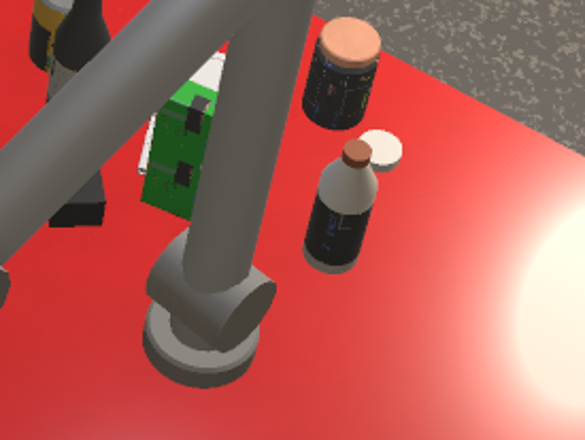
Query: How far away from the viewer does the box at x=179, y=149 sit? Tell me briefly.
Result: 2.85m, roughly.
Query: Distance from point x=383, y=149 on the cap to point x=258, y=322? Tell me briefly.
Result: About 0.34m apart.
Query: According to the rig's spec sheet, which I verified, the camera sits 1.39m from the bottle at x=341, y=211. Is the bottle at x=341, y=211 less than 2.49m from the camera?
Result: yes
